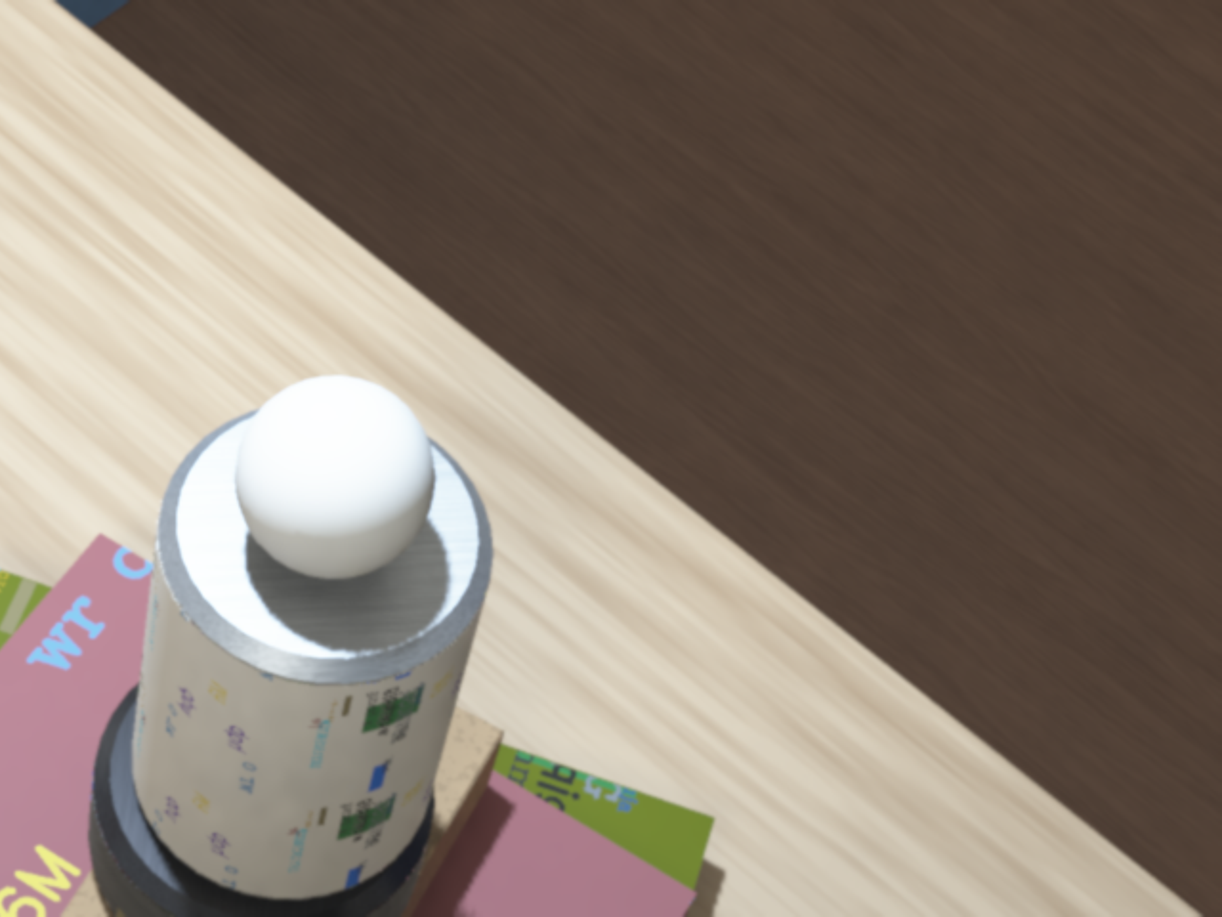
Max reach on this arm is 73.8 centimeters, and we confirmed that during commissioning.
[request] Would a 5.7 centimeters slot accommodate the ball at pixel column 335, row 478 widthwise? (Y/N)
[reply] Y.
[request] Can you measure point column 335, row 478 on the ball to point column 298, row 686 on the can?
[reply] 5.1 centimeters.
